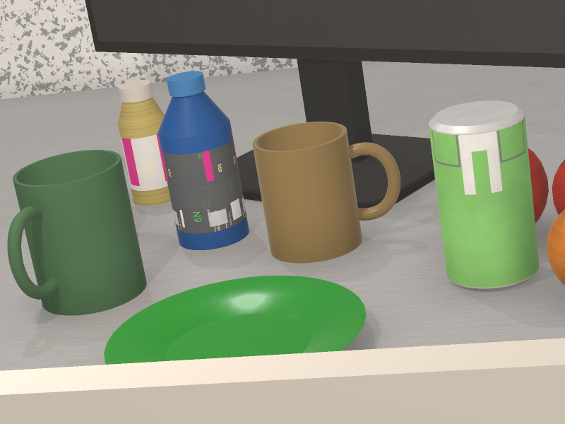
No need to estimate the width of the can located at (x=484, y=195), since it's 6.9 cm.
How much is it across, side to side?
6.9 cm.
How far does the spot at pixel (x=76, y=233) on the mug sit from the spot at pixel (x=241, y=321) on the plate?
Around 15.5 cm.
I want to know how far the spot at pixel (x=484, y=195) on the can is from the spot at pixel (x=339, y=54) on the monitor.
Around 33.5 cm.
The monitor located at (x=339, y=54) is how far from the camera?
Around 124.4 cm.
